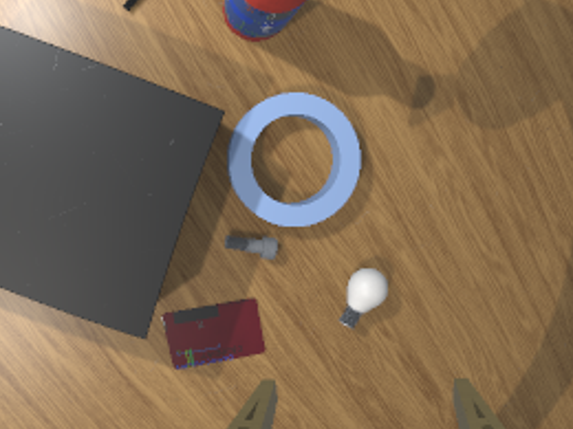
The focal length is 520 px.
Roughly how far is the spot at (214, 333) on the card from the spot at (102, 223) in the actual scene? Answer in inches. Close to 6.3 inches.
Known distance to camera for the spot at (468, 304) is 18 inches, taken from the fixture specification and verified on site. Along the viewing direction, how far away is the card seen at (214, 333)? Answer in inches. 16.2 inches.
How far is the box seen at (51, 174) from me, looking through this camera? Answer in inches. That's 11.8 inches.
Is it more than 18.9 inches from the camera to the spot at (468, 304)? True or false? False
